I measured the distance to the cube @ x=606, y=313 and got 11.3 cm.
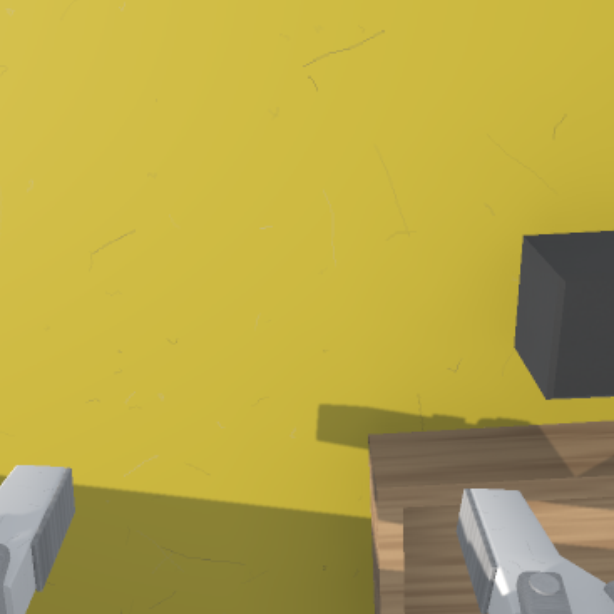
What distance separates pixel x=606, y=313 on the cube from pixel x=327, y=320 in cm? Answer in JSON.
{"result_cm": 4.6}

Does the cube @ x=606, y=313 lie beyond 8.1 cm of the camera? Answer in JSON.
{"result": true}

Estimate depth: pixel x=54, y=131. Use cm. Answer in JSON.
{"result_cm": 12.2}

